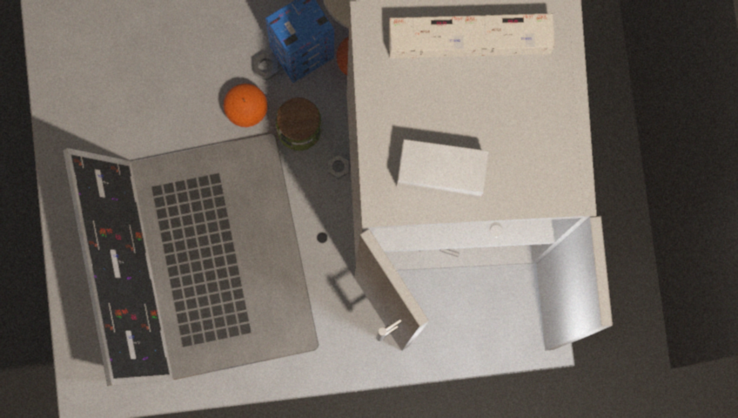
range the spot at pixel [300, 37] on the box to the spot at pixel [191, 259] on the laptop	0.4 m
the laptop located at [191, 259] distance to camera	2.7 m
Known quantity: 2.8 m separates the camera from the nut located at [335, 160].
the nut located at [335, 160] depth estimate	2.8 m
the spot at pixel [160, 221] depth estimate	2.8 m
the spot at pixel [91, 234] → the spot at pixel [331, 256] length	0.4 m
